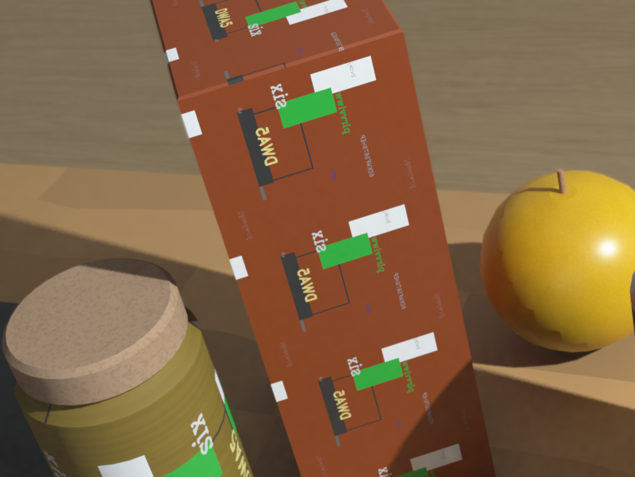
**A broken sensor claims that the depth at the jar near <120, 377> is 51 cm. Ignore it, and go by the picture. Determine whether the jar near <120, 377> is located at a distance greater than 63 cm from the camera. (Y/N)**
N

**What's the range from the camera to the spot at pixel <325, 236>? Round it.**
approximately 40 cm

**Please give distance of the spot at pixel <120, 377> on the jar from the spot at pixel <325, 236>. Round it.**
approximately 8 cm

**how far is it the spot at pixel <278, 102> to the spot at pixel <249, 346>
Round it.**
approximately 21 cm

